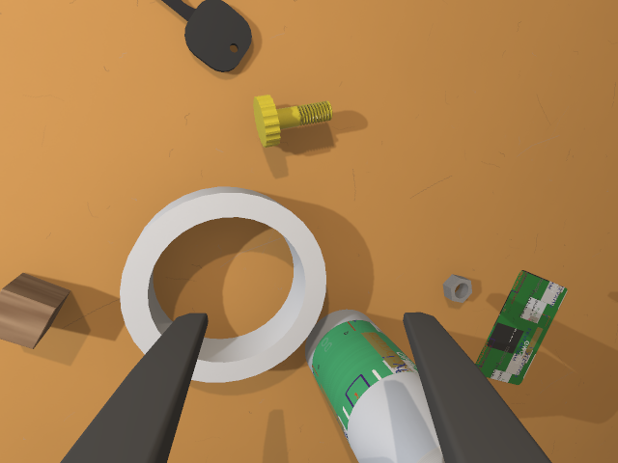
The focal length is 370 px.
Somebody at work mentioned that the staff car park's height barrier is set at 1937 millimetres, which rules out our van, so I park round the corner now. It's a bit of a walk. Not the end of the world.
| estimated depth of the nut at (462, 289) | 251 millimetres |
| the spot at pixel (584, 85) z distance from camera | 245 millimetres |
